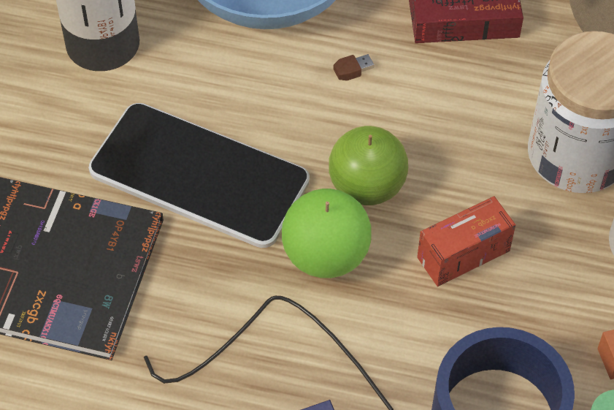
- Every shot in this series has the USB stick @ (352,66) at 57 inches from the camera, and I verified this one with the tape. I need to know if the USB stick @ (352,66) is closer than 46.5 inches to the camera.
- No.
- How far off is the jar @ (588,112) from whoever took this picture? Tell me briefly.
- Depth: 50.5 inches.
